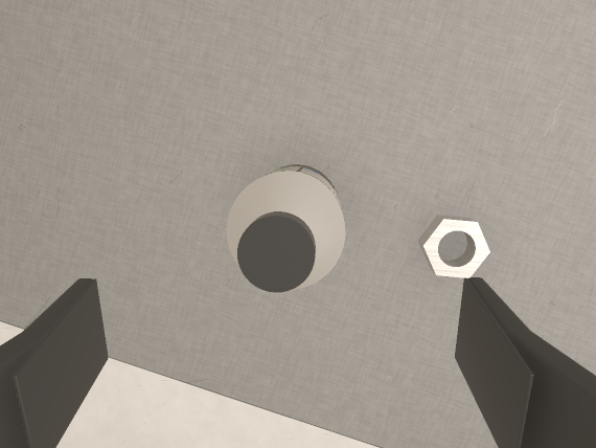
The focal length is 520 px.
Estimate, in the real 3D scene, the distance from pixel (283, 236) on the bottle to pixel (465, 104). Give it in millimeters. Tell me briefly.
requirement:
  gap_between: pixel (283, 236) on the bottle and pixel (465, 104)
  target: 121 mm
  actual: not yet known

About 212 mm.

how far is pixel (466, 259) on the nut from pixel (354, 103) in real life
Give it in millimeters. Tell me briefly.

Somewhere around 130 mm.

